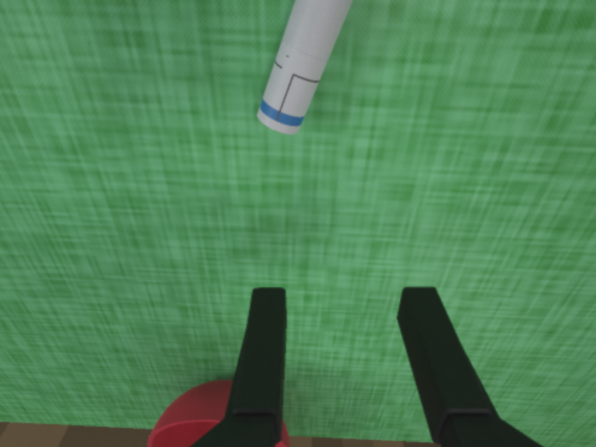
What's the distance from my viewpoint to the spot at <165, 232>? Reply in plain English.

Looks like 0.22 m.

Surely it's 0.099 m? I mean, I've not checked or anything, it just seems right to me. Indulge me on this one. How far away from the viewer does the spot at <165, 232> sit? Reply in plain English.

It's about 0.22 m away.

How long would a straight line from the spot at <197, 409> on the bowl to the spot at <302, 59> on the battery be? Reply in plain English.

Roughly 0.255 m.

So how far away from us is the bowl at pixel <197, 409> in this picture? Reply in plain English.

I'd estimate 0.264 m.

